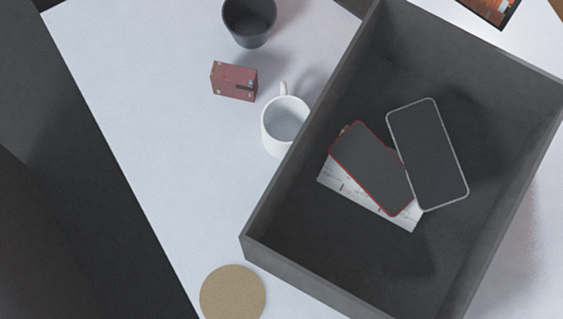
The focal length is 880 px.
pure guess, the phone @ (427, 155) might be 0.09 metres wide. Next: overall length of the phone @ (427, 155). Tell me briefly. Around 0.16 metres long.
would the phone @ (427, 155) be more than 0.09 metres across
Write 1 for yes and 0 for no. 0
